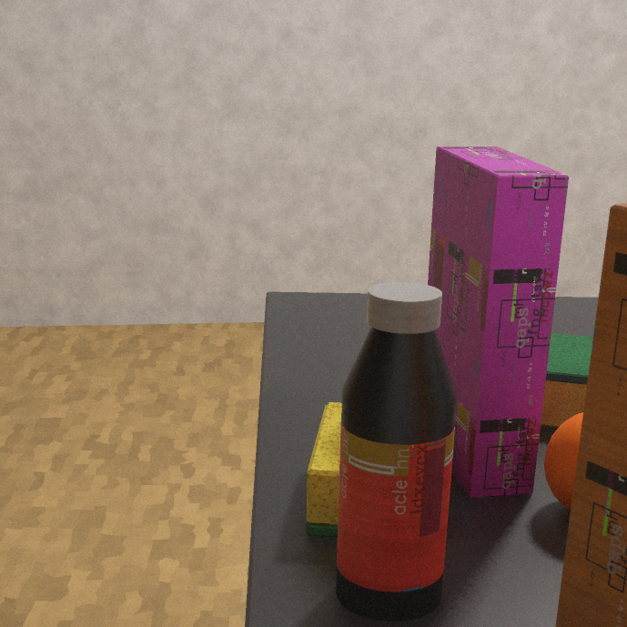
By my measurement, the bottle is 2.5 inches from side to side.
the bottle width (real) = 2.5 inches
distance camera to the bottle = 23.2 inches
